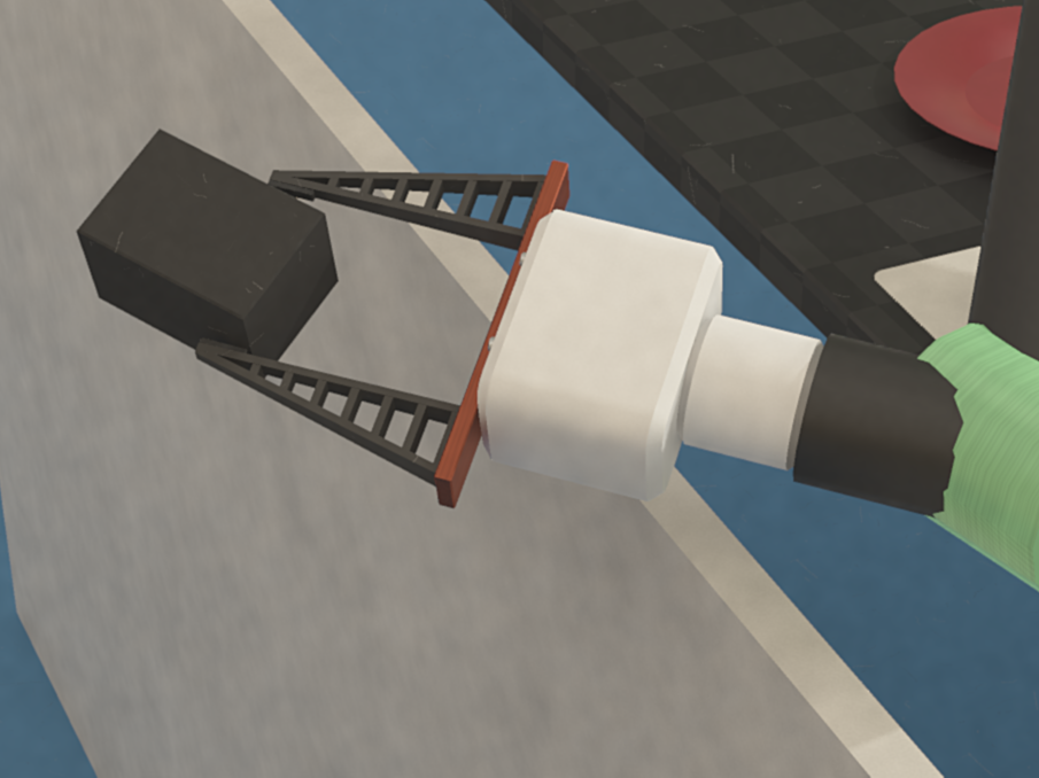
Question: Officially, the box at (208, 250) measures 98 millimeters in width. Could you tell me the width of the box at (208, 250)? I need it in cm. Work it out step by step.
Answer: Real span = 9.8 cm (your figure)
No estimate is needed, so the answer is 9.8 cm.
